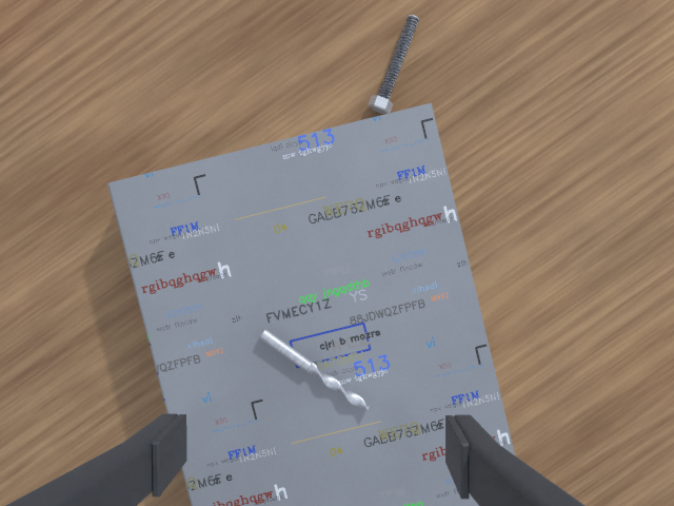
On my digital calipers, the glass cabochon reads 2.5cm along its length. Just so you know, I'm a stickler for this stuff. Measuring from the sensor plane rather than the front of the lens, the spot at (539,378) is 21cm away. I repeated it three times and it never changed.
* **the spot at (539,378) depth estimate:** 21cm
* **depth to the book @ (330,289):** 18.8cm
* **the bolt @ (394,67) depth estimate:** 20cm
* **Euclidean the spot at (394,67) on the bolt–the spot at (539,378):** 12.7cm
